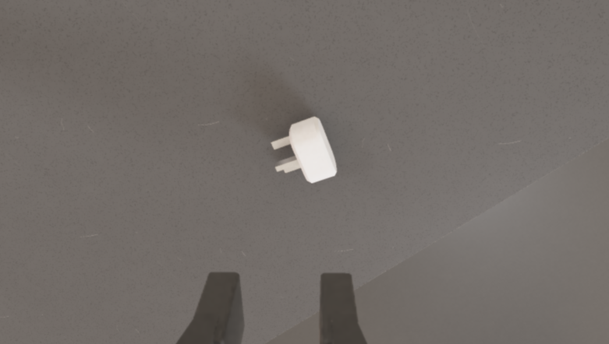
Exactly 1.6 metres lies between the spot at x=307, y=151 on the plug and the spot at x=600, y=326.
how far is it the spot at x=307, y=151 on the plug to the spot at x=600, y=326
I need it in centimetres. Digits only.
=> 160
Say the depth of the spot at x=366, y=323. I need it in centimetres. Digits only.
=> 133.2
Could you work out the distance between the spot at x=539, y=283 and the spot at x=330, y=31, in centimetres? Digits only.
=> 132.4
